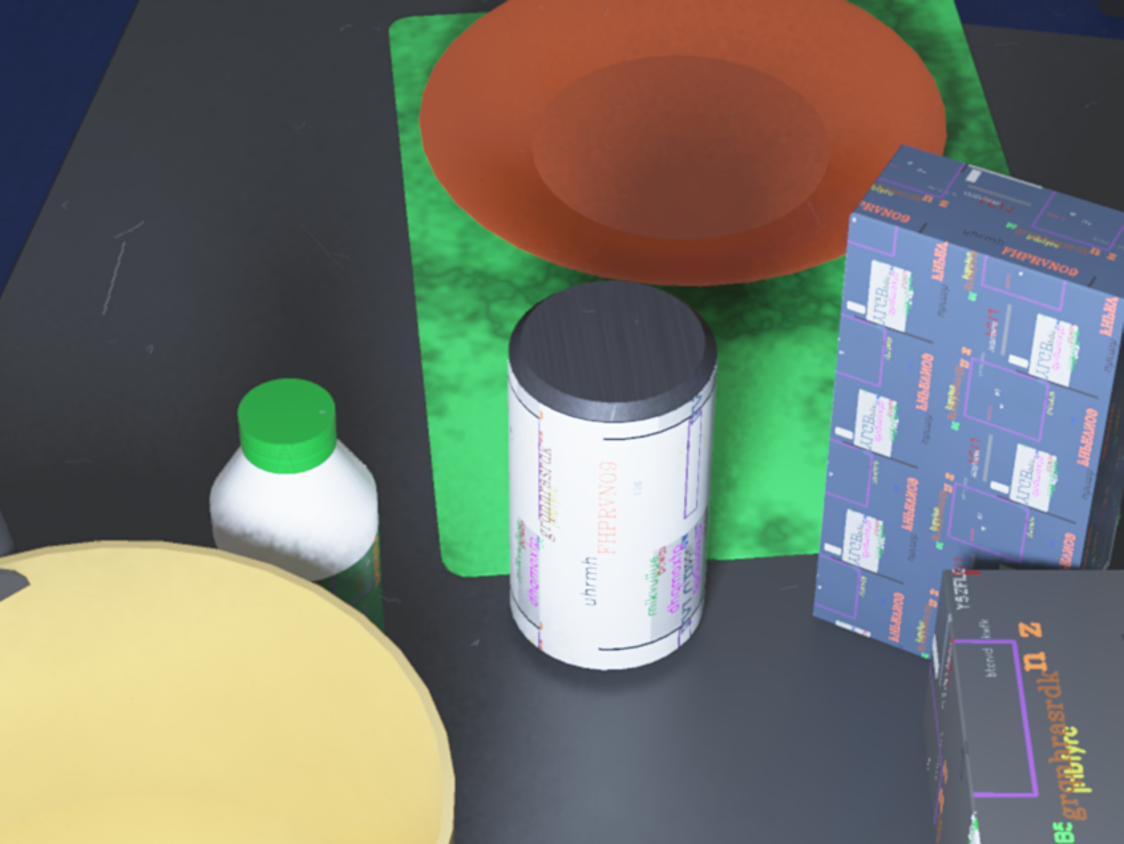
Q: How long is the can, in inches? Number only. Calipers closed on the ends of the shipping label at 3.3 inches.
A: 5.2
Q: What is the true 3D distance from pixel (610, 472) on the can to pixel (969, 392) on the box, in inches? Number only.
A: 4.5
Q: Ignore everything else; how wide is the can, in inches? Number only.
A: 2.5
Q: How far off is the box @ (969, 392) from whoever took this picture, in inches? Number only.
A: 36.8
